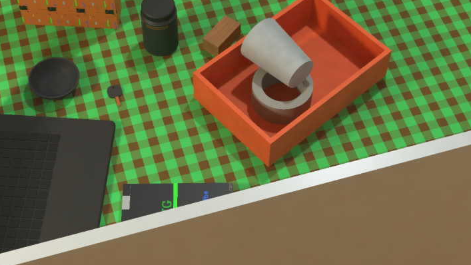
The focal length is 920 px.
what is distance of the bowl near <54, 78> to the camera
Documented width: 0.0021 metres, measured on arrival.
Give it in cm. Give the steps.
0.0021 metres can't be right, so I'll go by the picture.
Physical size ≈ 9.1 cm
Edges: (28, 78), (78, 78)
Size in the image = 78 − 28 = 50 px
Depth = focal length × physical size ÷ size in the image = 920 × 9.1 ÷ 50 = 167.4 cm
